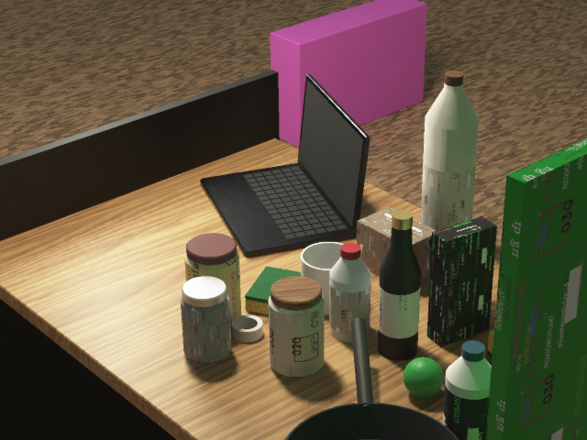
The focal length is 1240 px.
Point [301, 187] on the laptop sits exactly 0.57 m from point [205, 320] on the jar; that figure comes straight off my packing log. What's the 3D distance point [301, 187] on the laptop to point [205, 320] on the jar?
0.57 m

